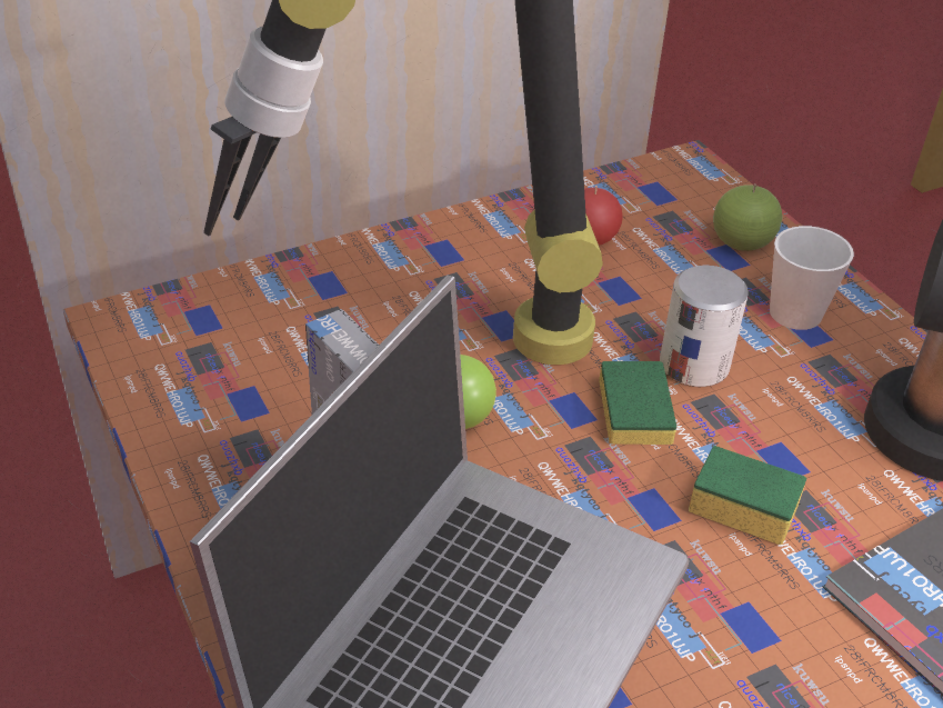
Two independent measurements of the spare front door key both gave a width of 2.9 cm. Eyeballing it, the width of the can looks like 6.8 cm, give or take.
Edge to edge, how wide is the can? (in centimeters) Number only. 7.1
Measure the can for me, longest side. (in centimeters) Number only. 12.5
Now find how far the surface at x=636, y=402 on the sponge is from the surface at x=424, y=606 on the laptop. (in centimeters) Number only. 32.6
